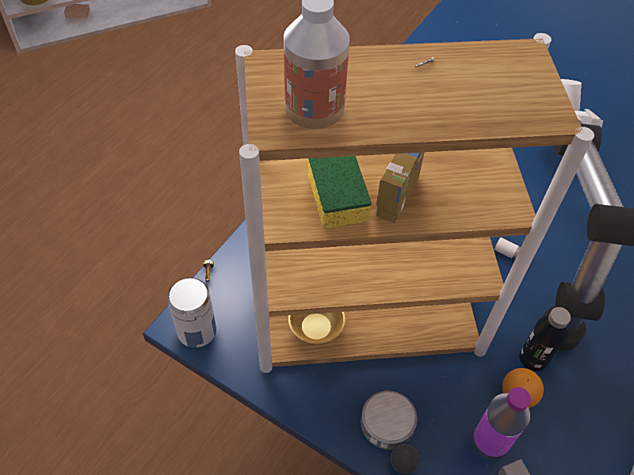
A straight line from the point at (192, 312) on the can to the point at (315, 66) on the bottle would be 20 inches long.
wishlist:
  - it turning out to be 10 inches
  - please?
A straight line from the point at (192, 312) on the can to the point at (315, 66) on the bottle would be 20 inches long.
